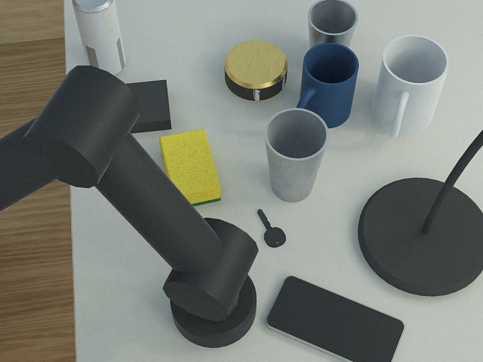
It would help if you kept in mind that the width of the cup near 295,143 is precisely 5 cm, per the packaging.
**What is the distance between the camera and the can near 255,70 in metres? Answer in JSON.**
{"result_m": 0.814}

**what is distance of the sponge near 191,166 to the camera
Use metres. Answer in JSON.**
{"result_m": 0.755}

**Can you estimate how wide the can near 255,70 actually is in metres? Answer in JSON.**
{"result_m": 0.061}

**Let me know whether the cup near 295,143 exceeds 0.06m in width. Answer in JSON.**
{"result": false}

